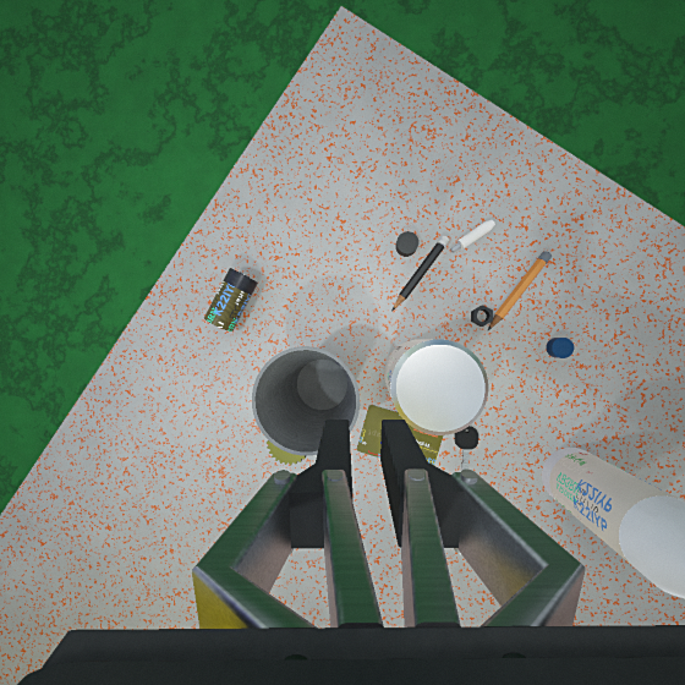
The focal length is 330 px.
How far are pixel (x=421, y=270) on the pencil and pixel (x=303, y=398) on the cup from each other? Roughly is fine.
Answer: I'd say 19 centimeters.
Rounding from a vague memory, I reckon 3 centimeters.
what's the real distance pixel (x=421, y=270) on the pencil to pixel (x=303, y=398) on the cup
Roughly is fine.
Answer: Just about 19 centimeters.
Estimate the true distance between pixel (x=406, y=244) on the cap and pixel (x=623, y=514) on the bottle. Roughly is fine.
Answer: 29 centimeters or so.
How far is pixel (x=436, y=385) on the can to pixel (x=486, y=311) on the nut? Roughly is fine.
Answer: Close to 14 centimeters.
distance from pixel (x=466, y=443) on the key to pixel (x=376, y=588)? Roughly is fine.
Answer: Looks like 19 centimeters.
